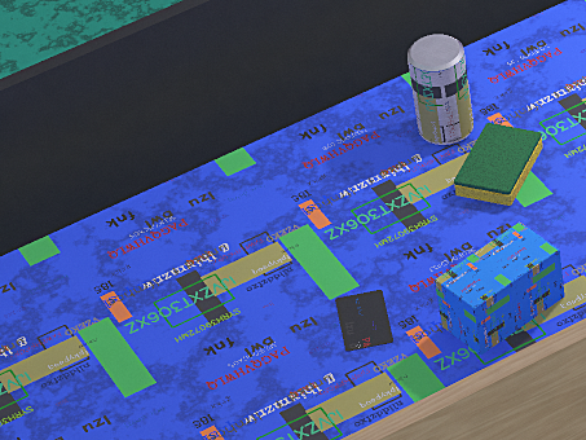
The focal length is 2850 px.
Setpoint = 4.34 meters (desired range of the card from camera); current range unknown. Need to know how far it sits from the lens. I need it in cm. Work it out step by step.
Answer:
Physical size ~ 5.3 cm
Edge pixels: (340, 325), (387, 315)
Apparent size = sqrt((387 - 340)**2 + (325 - 315)**2) = 48 px
Depth = focal length * physical size / apparent size = 2850 * 5.3 / 48 = 314.7 cm
